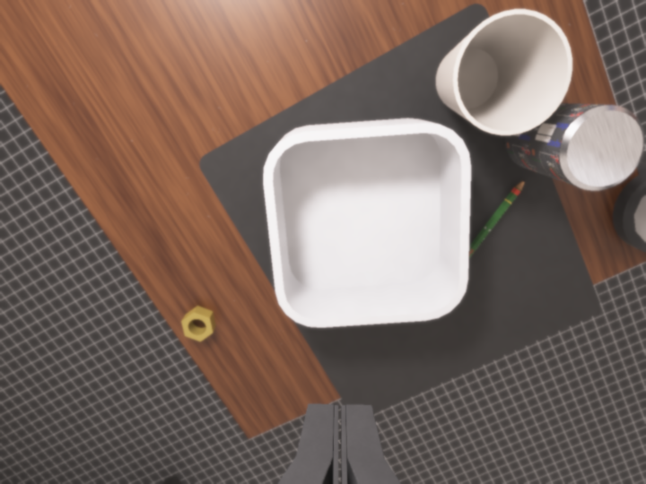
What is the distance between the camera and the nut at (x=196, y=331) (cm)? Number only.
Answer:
53.3
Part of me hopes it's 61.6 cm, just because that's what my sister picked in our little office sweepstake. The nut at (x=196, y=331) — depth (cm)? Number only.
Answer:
53.3
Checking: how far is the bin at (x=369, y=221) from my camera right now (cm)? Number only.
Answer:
50
